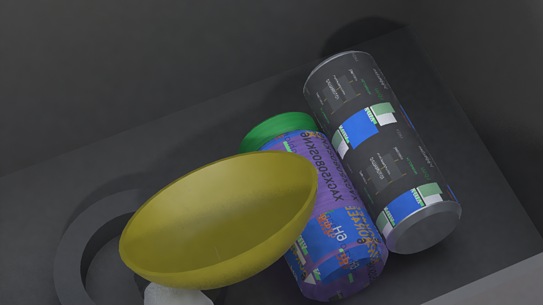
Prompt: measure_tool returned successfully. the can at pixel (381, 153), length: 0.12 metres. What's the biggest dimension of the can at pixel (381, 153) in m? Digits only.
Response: 0.12

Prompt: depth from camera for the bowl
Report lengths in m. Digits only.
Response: 0.728

